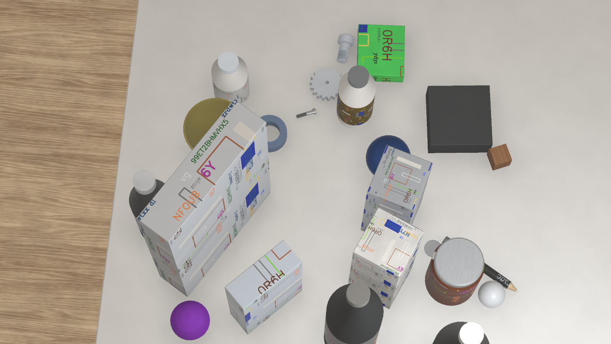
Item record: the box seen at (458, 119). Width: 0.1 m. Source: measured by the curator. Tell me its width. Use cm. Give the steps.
Physical size = 10.0 cm (from the question)
Answer: 10.0 cm
